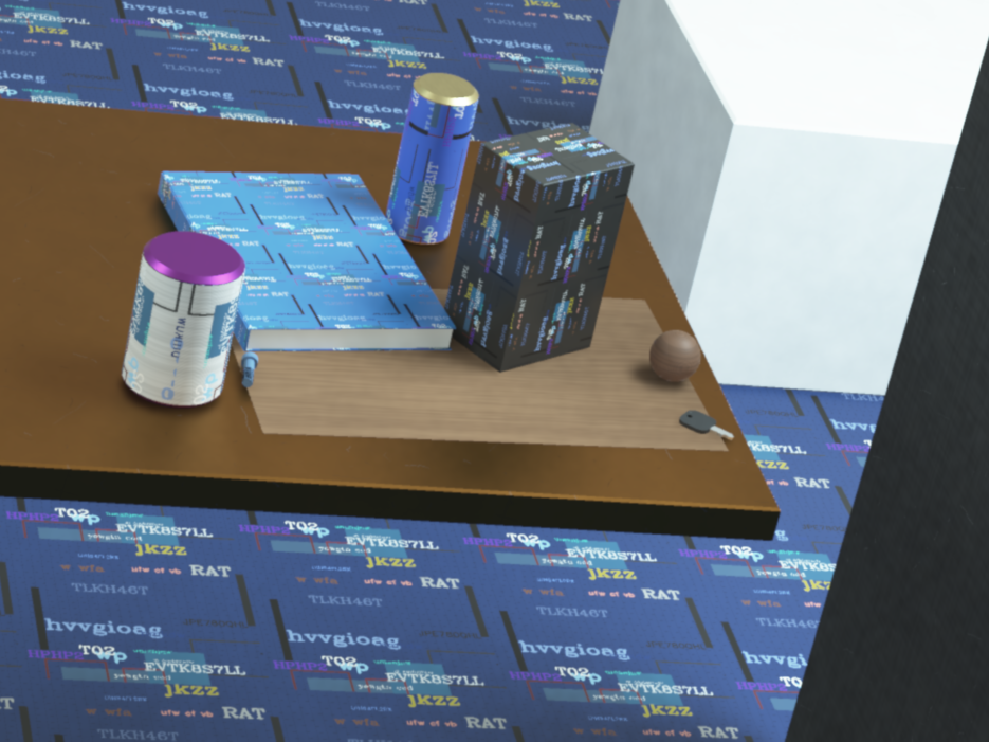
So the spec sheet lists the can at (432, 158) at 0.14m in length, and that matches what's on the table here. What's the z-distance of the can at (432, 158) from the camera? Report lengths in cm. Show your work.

Real size ≈ 14.0 cm (from the question)
Endpoints: (412, 243), (449, 74)
Apparent size = √((449 - 412)² + (243 - 74)²) = 173 px
Focal length ≈ 3610 px
Distance from the camera = focal length · real size / apparent size = 3610 · 14.0 / 173 = 292.1 cm
